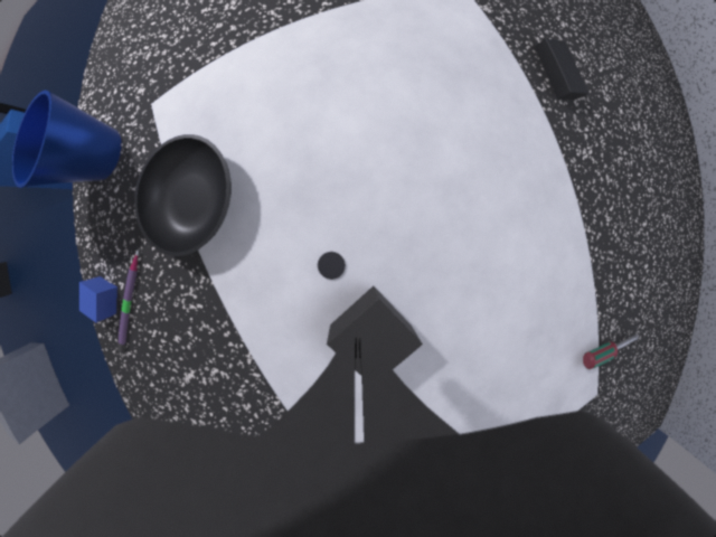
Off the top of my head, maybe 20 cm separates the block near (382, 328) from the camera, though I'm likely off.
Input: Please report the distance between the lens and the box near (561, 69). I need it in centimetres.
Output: Approximately 17 cm
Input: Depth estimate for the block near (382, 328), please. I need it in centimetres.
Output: Approximately 18.1 cm
